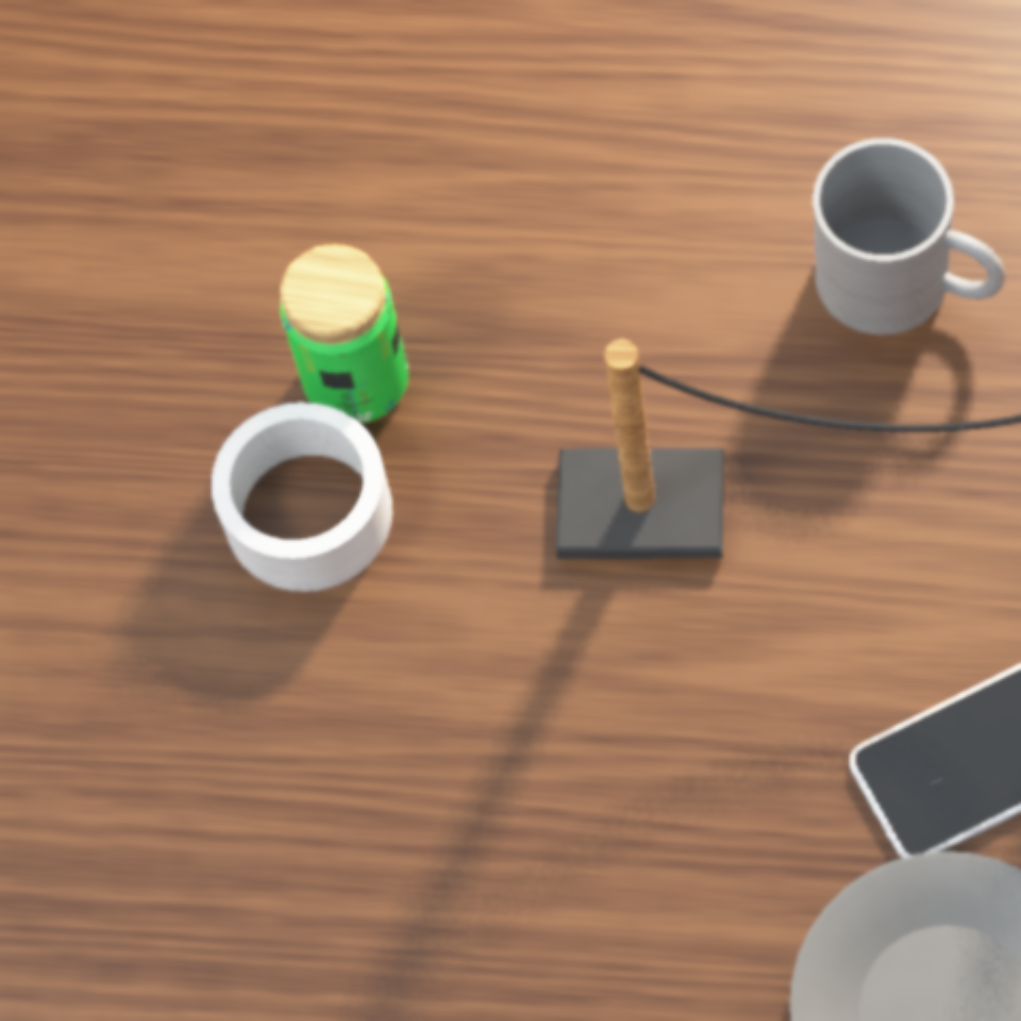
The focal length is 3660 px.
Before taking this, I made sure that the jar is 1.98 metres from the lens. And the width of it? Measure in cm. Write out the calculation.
Distance = 198.0 cm (given)
Opposite edges: (291, 347), (395, 321)
Size in pixels = √((395 − 291)² + (347 − 321)²) = 107 px
Real size = distance × size in pixels / focal length = 198.0 × 107 / 3660 = 5.8 cm
